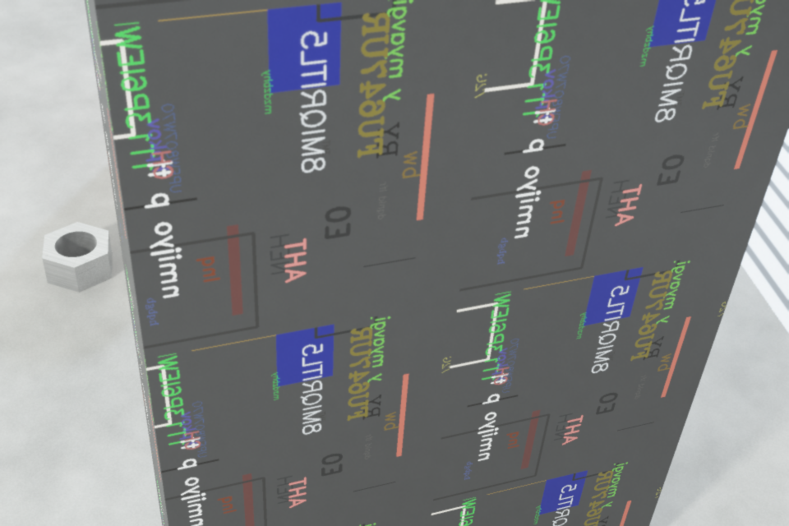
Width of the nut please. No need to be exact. 3 cm.
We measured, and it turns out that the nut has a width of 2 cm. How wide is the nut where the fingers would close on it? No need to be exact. 2 cm.
